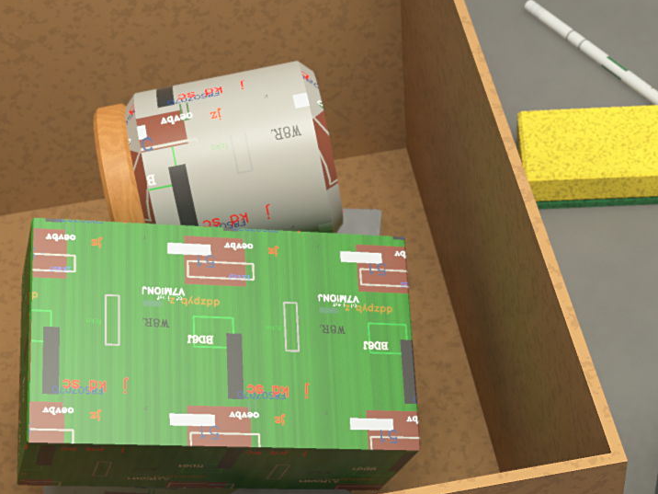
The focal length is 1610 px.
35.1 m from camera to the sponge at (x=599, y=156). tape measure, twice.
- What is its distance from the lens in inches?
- I think there's been a mix-up: it looks like 35.1 inches, not 35.1 m.
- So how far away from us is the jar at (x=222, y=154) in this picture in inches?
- I'd say 28 inches.
